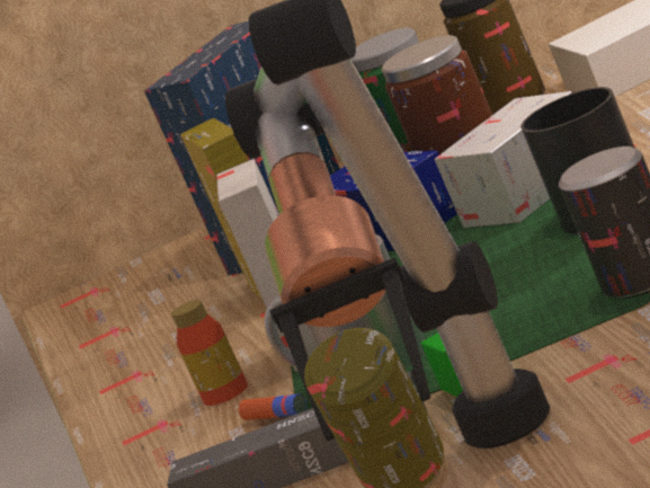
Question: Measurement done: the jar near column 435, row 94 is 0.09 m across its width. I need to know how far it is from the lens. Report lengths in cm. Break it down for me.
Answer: Real size = 9.0 cm (as stated)
Endpoints: (396, 112), (476, 78)
Size in pixels = √((476 - 396)² + (112 - 78)²) = 87 px
Focal length ≈ 2910 px
Distance from the camera = focal length × real size / size in pixels = 2910 × 9.0 / 87 = 301.0 cm
